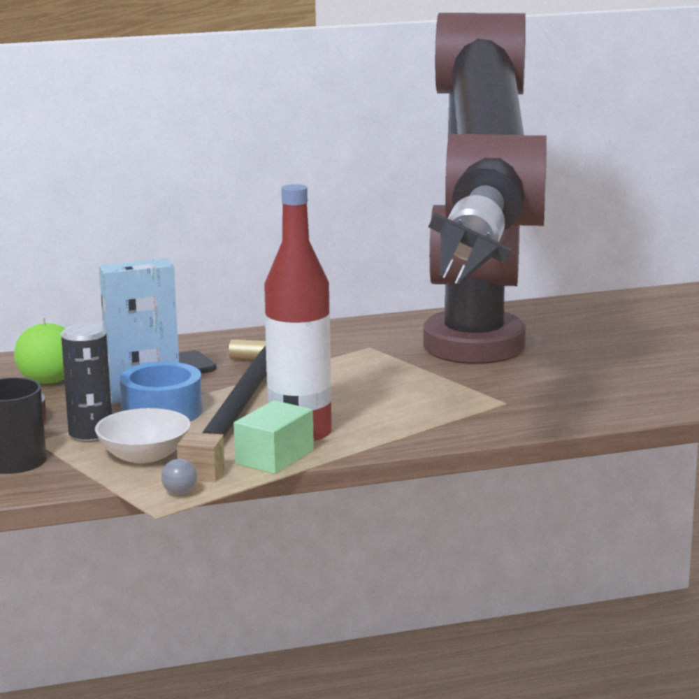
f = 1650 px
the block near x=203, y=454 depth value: 6 feet
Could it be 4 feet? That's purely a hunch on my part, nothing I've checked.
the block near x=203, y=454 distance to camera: 6 feet
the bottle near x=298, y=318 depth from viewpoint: 6 feet
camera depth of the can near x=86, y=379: 6 feet
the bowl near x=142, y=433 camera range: 6 feet
